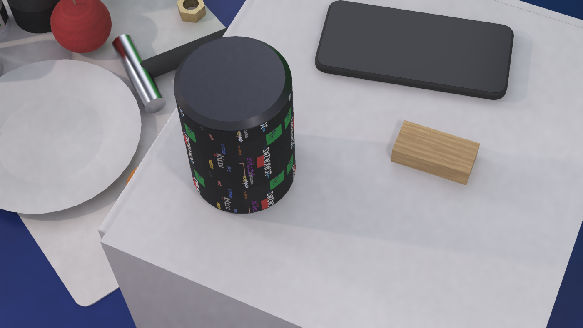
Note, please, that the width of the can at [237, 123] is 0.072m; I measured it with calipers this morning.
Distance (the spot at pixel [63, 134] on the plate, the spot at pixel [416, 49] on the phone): 0.533m
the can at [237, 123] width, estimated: 0.072m
